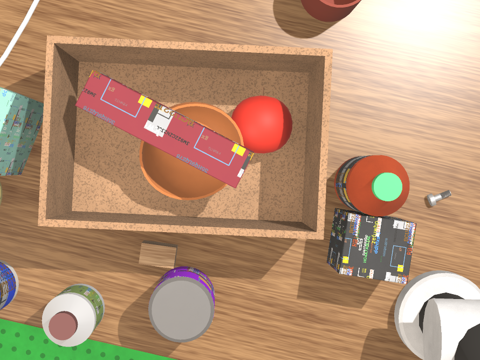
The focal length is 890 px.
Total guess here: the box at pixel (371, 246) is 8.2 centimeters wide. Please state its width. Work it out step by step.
Distance ≈ 98.3 cm
Edge pixels: (366, 277), (375, 216)
Span in pixels = √((375 − 366)² + (277 − 216)²) = 62 px
Actual span = distance × span in pixels ÷ focal length = 98.3 × 62 ÷ 890 = 6.8 cm
